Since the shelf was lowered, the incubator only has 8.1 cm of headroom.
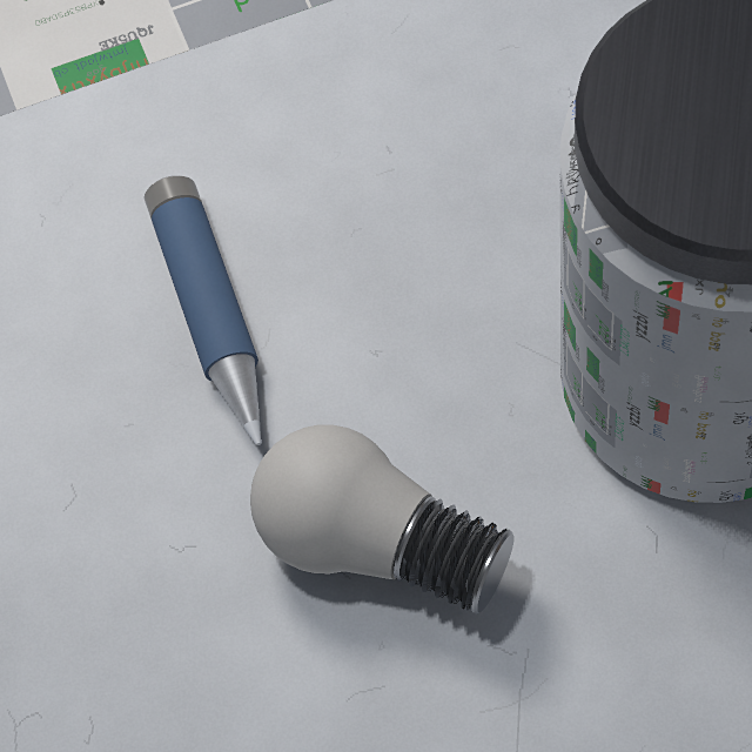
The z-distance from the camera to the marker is 60.3 cm.
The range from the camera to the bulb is 55.2 cm.
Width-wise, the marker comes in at 1.6 cm.
